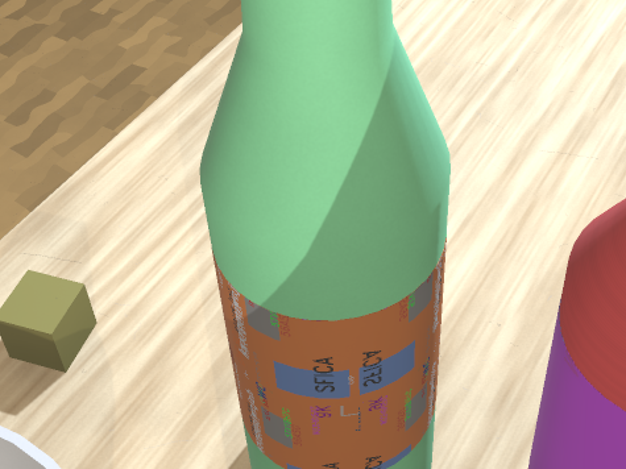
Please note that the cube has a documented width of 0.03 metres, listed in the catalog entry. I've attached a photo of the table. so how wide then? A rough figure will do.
0.03 metres

